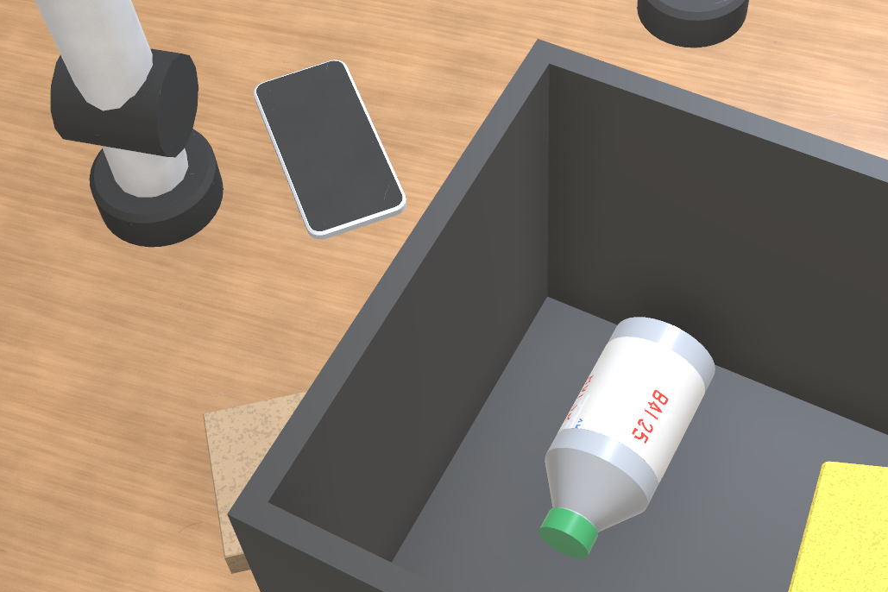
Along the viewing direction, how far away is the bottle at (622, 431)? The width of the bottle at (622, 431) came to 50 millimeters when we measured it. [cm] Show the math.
Actual size = 5.0 cm (your figure)
Endpoints: (568, 413), (667, 465)
Apparent size = √((667 - 568)² + (465 - 413)²) = 112 px
Focal length ≈ 1480 px
Distance from the camera = focal length × actual size / apparent size = 1480 × 5.0 / 112 = 66.1 cm
